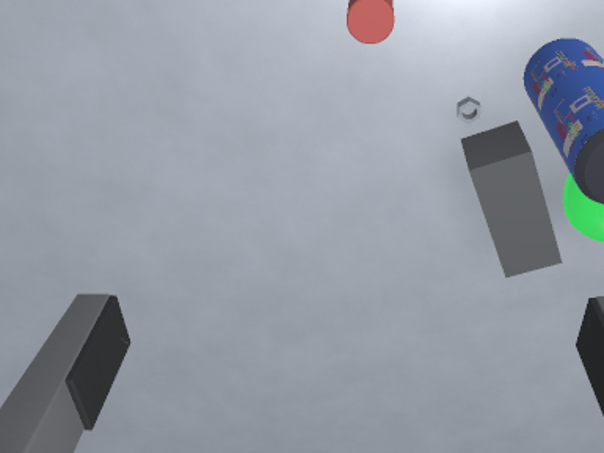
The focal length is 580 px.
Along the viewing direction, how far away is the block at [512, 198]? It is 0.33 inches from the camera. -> It looks closer to 16 inches, so I'd double-check that 0.33 inches.
